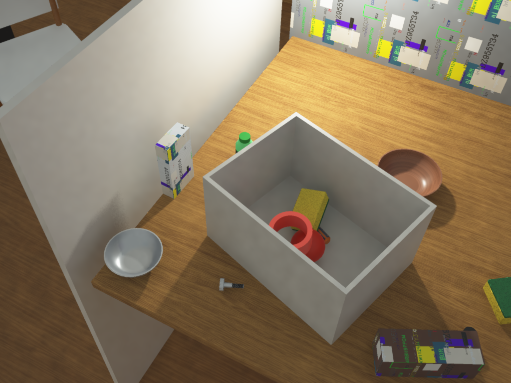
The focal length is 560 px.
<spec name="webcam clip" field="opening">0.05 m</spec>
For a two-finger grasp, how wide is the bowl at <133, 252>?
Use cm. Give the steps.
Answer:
Depth ~ 130.4 cm
Edges: (104, 252), (162, 252)
Span in pixels = 162 - 104 = 58 px
Physical span = depth * span in pixels / focal length = 130.4 * 58 / 560 = 13.5 cm
